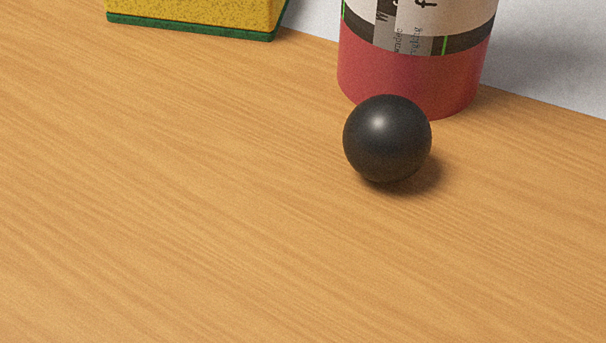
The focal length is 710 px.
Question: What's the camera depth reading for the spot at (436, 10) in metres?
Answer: 0.313 m.

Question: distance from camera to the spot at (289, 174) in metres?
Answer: 0.329 m.

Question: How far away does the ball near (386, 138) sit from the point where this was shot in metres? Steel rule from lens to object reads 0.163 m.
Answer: 0.163 m.

